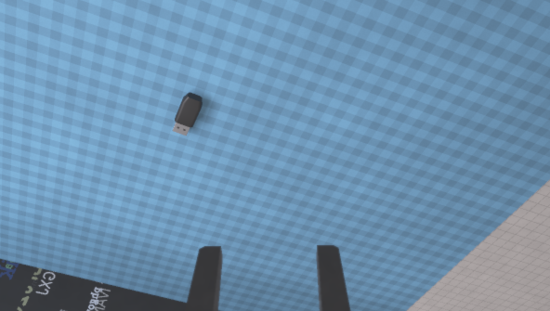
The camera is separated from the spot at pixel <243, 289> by 57 cm.
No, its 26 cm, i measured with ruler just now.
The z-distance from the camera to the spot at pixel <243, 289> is 26 cm.
